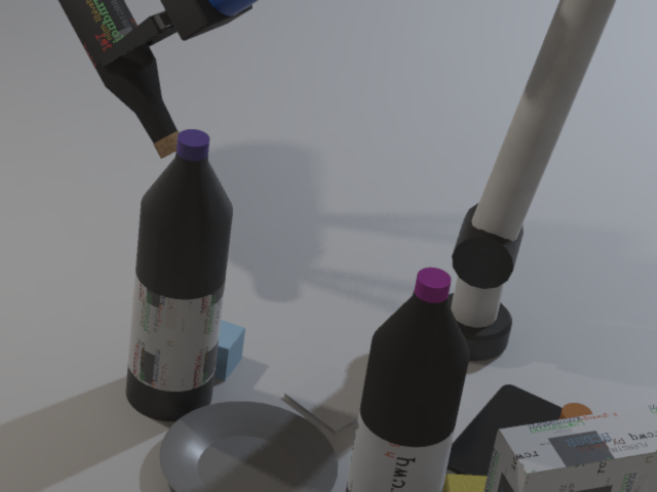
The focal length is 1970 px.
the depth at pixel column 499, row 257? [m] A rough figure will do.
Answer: 2 metres.
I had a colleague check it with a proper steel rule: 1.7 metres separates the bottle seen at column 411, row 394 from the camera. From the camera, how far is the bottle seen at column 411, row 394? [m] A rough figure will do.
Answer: 1.7 metres.
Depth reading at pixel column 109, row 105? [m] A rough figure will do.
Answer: 2.4 metres.
